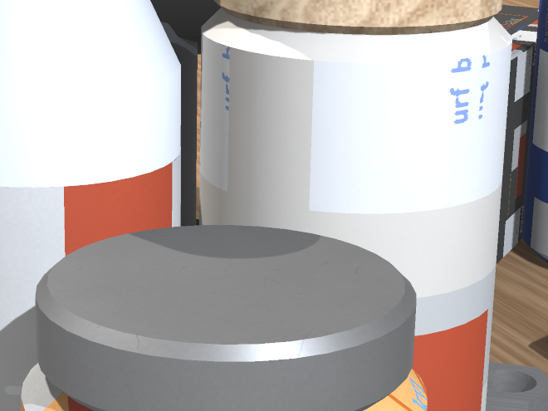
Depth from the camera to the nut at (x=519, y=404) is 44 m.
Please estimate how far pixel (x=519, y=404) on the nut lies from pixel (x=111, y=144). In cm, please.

Approximately 18 centimetres.

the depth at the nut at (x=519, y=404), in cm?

That 44 m doesn't fit this picture. I'd estimate 44 centimetres.

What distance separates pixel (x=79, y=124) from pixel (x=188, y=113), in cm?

Approximately 14 centimetres.

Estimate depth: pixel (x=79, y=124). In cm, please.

Approximately 30 centimetres.

